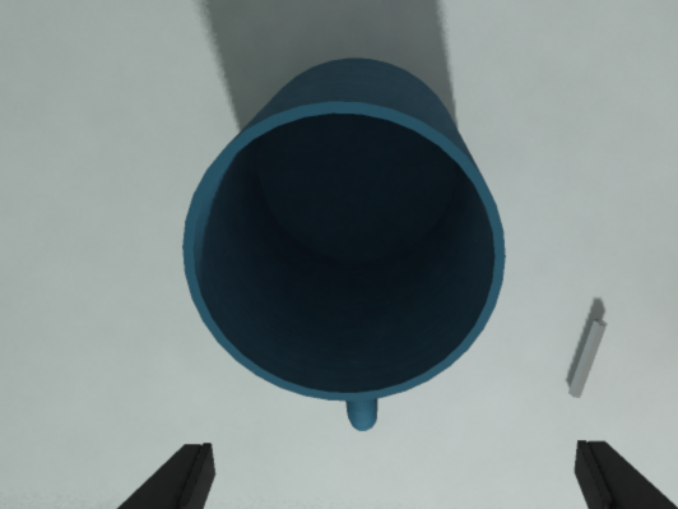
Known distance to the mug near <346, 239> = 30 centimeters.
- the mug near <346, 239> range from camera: 30 centimeters
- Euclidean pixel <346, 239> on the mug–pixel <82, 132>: 11.9 centimeters
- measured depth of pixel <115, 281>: 31.8 centimeters
